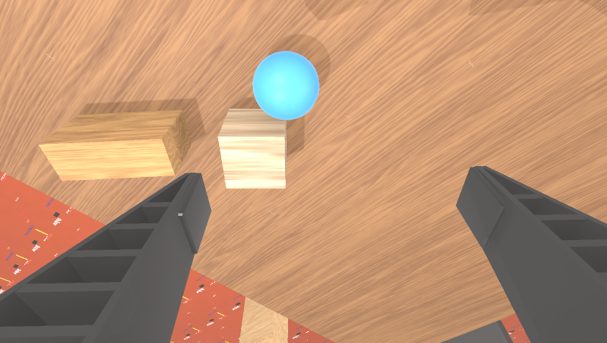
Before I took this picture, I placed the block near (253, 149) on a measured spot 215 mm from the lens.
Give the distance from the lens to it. 215 mm.
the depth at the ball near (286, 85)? 190 mm.
